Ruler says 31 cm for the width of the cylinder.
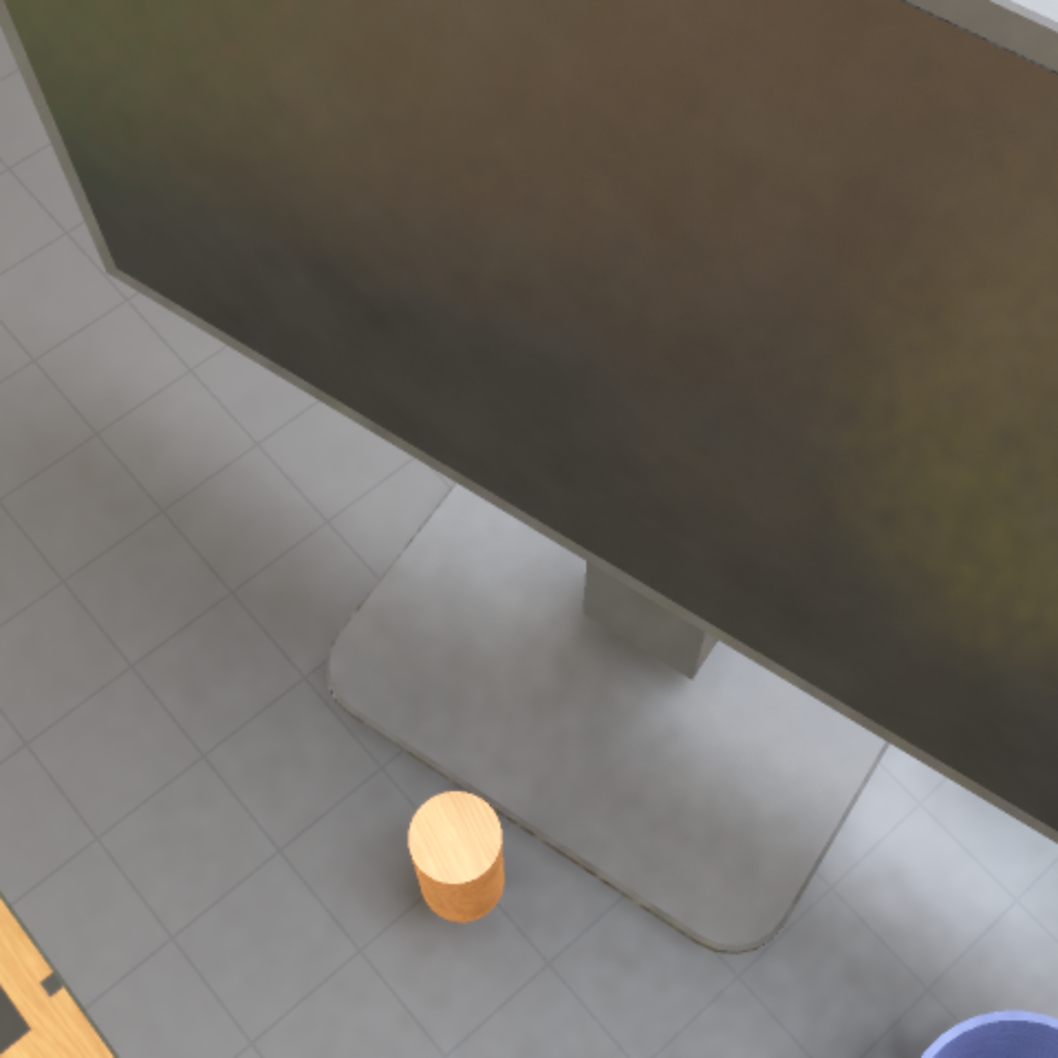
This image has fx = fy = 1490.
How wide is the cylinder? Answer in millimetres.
31 cm can't be right. It looks like about 31 mm.
